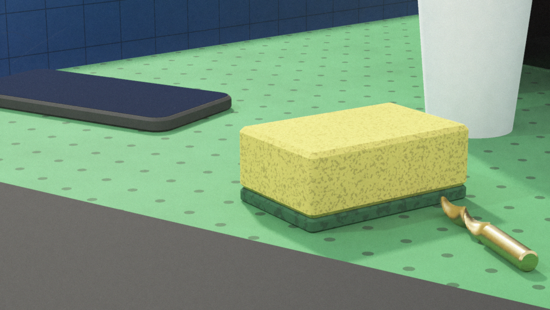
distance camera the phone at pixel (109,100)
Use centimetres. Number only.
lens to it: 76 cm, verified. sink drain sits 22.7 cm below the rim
76
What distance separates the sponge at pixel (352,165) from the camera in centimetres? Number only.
54.1
